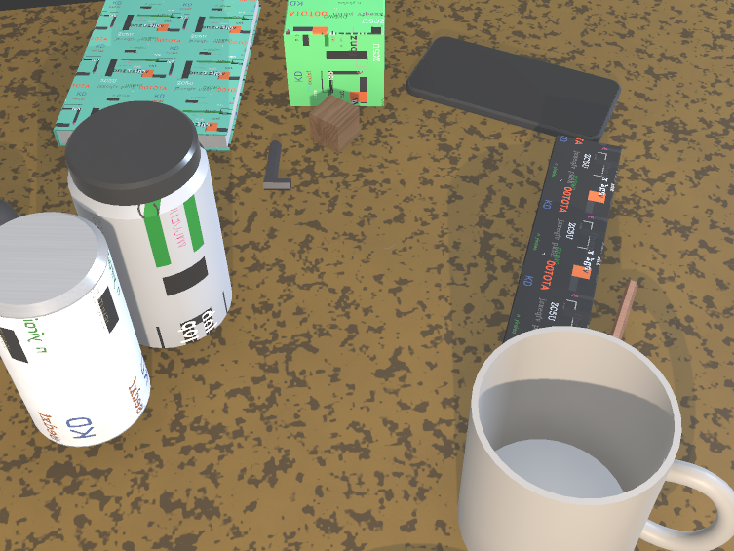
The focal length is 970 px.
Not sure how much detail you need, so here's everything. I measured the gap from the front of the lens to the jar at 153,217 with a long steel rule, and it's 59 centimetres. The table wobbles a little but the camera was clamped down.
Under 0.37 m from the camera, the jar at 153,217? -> no
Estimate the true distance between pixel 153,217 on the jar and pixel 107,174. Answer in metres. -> 0.038
